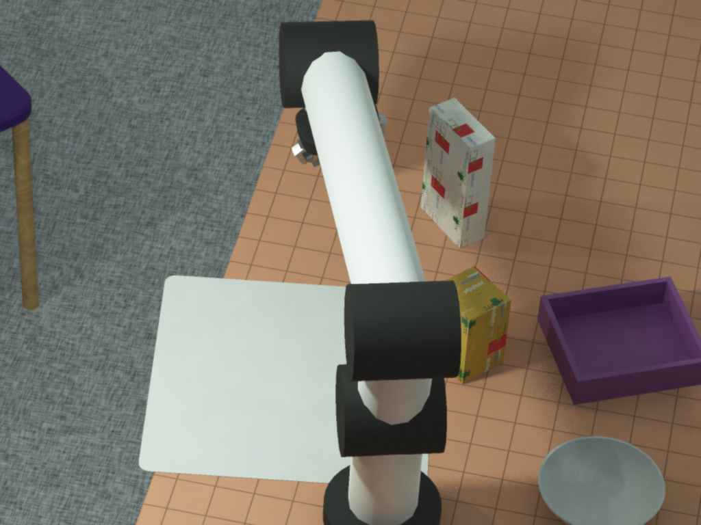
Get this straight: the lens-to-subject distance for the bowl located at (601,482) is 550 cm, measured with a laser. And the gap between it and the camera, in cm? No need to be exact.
It's 550 cm away.

